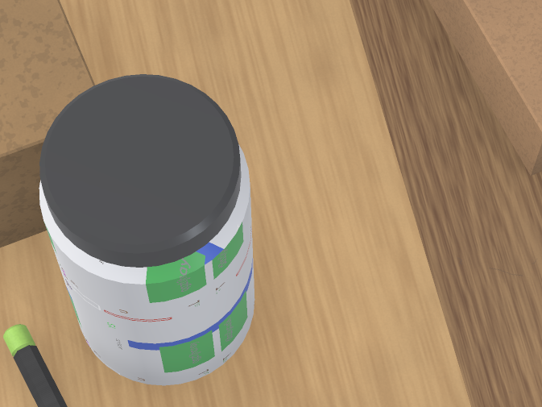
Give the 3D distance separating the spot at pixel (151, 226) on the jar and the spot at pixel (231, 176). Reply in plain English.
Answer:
As the crow flies, the spot at pixel (151, 226) on the jar to the spot at pixel (231, 176) is 3 cm.
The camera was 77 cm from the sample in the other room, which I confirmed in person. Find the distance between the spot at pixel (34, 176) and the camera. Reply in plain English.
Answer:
Measured from the camera, the spot at pixel (34, 176) is 54.8 cm away.
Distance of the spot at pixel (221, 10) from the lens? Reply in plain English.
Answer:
The spot at pixel (221, 10) sits 63.5 cm from the camera.
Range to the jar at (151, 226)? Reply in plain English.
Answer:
Relative to the camera, the jar at (151, 226) sits at a depth of 45.2 cm.
